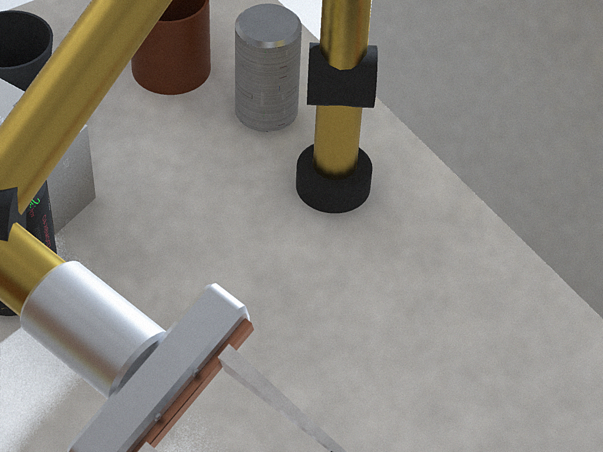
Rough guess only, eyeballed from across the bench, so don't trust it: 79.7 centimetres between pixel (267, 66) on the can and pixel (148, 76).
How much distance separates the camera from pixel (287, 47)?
~131.8 centimetres
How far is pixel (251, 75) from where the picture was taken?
~134.3 centimetres
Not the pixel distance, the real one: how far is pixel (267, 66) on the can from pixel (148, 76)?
~15.6 centimetres
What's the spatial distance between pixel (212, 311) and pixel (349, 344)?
~43.3 centimetres
